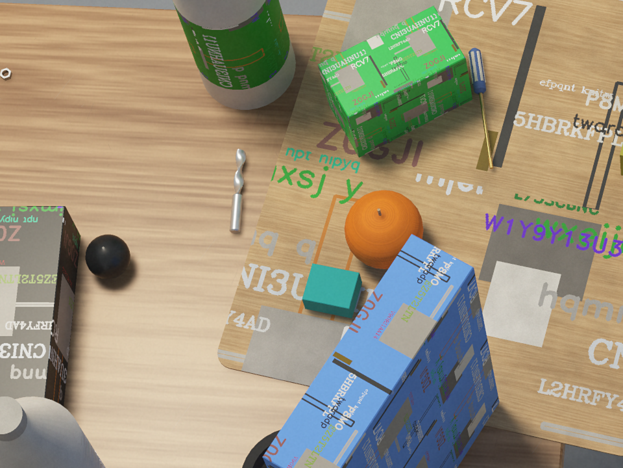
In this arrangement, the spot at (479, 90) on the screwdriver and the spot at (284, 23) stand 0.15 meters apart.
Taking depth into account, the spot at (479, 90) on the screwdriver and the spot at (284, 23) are 0.15 meters apart.
